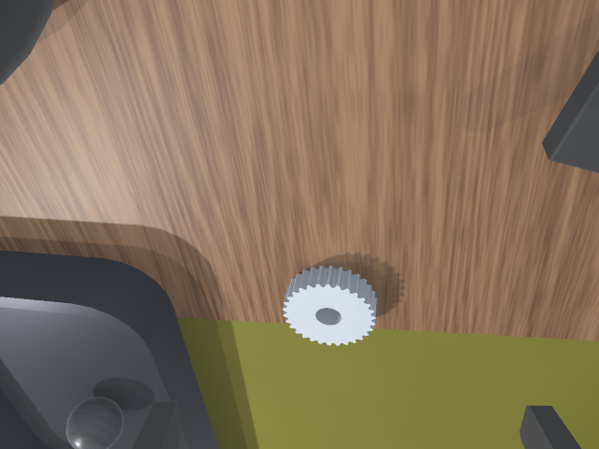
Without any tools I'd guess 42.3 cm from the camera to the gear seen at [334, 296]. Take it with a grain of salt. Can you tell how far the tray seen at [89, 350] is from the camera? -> 29.6 cm.
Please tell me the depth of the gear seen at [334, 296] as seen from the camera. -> 21.8 cm.
